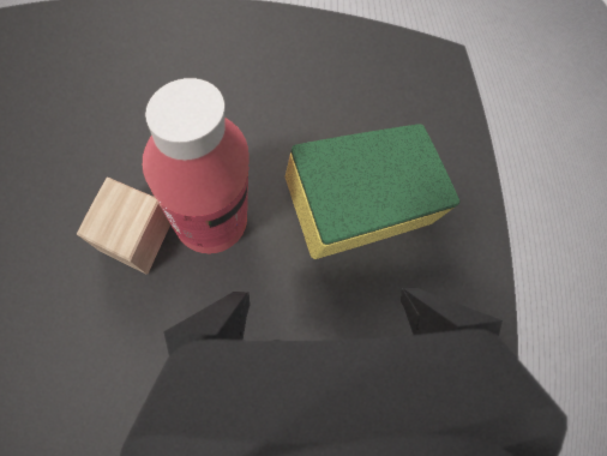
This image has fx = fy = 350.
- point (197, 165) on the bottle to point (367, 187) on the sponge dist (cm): 11
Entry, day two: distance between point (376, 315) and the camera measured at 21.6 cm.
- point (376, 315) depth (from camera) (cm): 21.6
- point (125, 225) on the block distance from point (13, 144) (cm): 15.6
